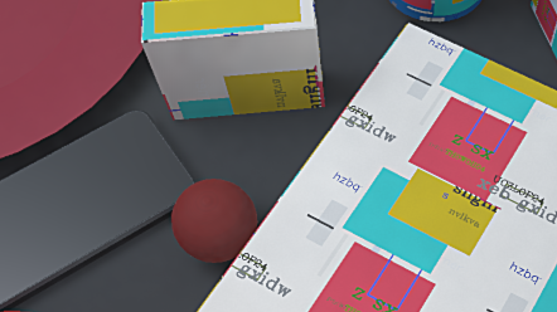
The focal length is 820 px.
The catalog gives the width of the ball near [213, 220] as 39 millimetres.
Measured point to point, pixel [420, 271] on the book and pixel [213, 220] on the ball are 102 millimetres apart.
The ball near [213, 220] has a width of 39 millimetres.
